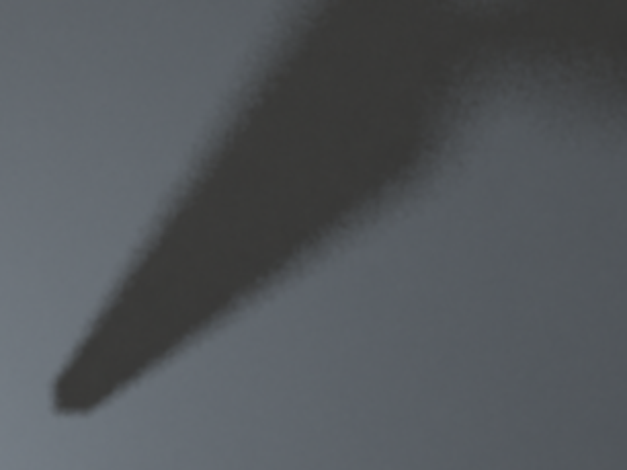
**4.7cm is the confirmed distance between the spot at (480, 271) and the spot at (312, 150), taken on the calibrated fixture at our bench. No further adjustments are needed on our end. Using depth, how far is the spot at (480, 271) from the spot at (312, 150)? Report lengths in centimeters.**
4.7cm.

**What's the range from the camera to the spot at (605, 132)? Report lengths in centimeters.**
21.8cm.

